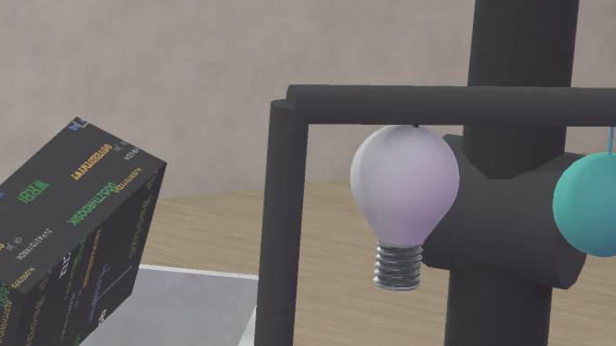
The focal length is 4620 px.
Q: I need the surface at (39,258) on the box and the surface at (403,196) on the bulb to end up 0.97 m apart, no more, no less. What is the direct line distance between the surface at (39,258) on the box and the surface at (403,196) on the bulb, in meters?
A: 0.26
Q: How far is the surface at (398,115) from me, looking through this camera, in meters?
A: 2.46
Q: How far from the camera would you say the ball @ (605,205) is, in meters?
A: 2.48
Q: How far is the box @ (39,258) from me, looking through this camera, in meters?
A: 2.61
